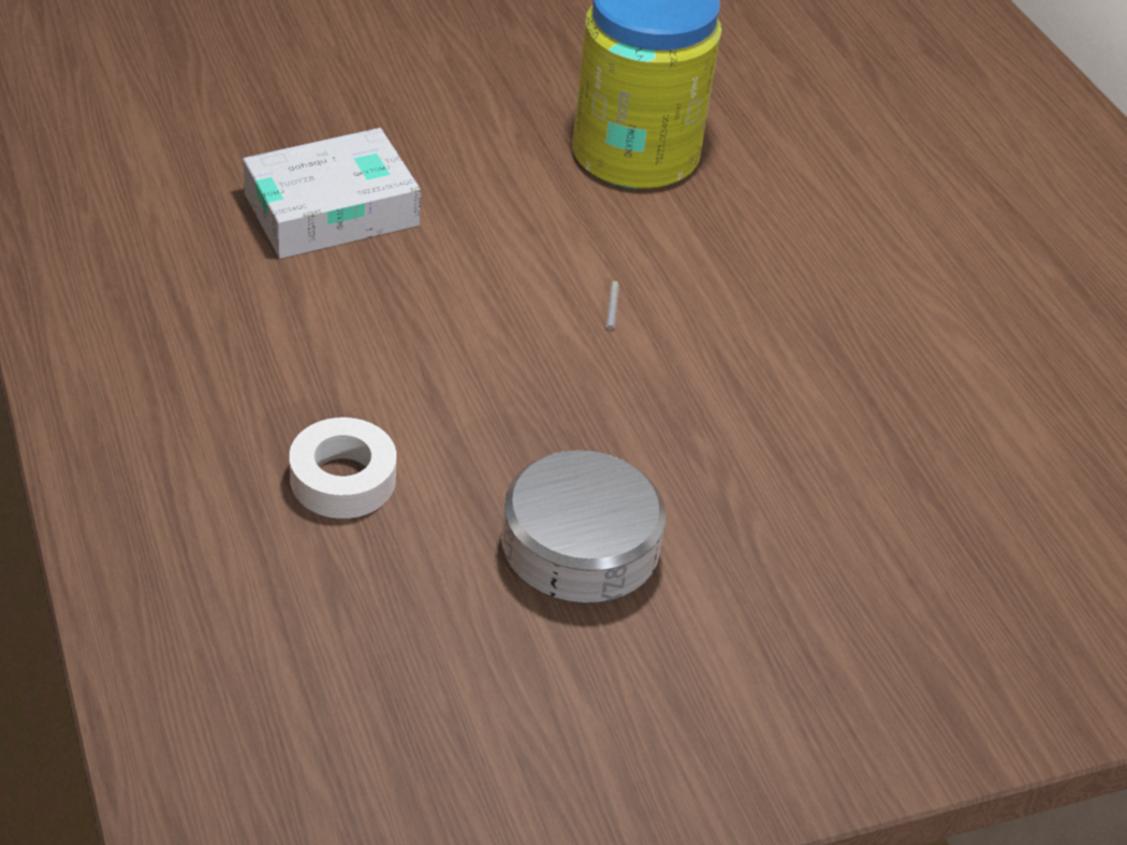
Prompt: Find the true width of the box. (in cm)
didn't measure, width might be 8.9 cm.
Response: around 10.2 cm

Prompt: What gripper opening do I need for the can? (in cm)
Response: around 8.3 cm

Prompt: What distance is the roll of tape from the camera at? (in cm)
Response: around 97.8 cm

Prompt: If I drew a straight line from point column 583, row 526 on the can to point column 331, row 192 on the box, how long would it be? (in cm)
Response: around 31.6 cm

